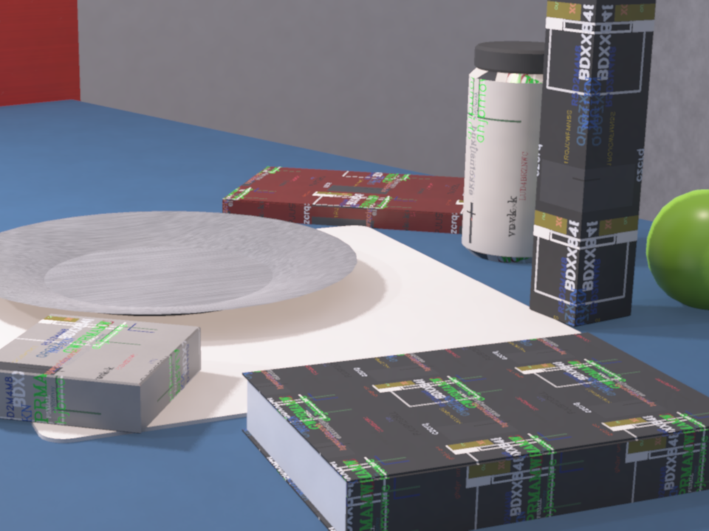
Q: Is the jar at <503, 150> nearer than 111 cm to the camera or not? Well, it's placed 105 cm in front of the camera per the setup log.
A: Yes
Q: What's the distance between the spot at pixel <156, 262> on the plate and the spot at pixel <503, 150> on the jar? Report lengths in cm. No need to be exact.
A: 29 cm
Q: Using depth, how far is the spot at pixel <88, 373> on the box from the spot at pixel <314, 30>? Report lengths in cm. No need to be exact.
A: Straight line: 425 cm.
